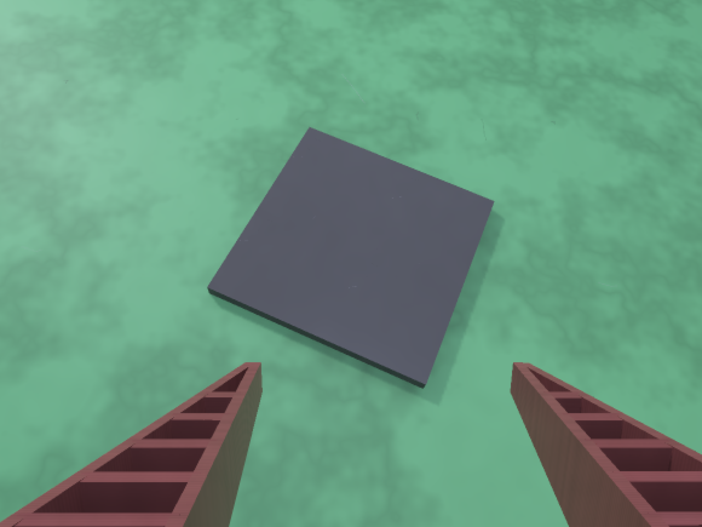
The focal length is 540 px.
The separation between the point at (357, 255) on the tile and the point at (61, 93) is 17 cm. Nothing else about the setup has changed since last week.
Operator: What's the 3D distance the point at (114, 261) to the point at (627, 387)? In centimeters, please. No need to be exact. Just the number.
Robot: 22
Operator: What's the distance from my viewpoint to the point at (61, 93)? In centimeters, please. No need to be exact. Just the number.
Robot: 27
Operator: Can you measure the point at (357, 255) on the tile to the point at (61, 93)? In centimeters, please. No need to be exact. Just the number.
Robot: 17
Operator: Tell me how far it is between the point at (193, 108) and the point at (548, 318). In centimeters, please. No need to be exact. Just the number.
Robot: 20
